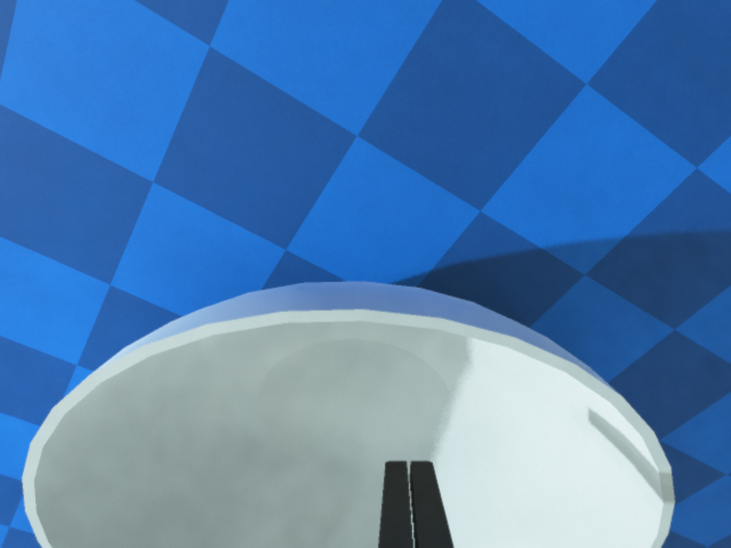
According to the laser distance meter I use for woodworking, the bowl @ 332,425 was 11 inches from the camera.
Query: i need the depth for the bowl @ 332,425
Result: 11 inches
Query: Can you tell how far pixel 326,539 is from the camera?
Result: approx. 12.1 inches
